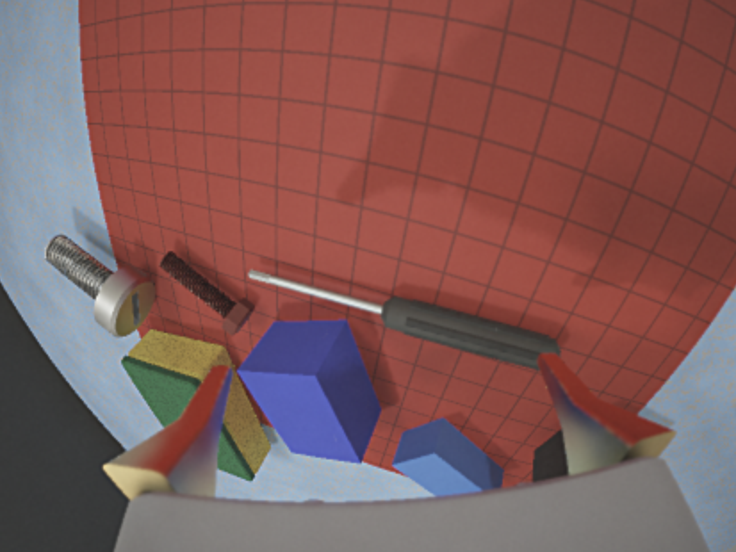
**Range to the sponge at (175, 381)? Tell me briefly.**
18.2 centimeters or so.

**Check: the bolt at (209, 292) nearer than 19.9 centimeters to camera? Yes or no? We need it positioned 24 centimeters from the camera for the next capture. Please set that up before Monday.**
yes

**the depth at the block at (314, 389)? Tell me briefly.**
Maybe 14.2 centimeters.

